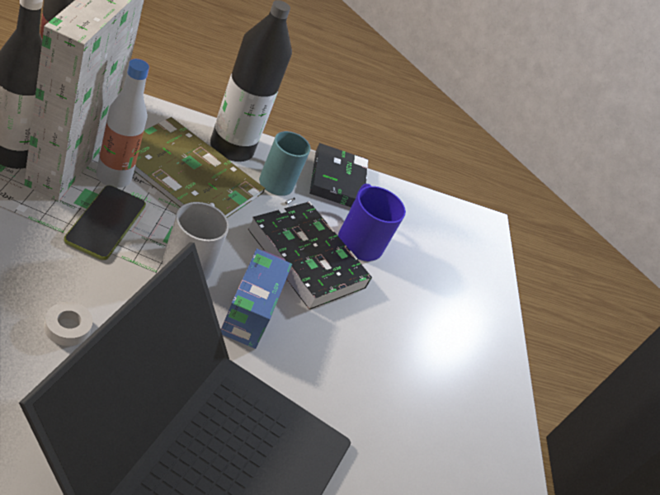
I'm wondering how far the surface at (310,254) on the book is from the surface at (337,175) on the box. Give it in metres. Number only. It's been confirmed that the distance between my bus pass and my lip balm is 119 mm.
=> 0.24
